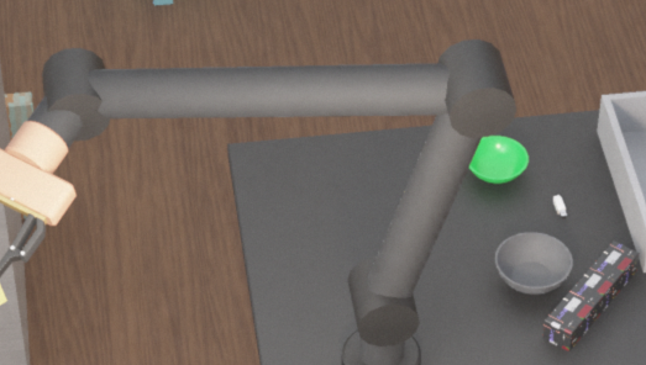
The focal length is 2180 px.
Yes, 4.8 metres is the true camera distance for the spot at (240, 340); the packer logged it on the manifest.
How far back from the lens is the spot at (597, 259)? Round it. 3.5 metres
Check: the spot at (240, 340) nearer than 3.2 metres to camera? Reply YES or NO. NO
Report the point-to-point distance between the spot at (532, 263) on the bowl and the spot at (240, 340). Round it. 1.4 metres
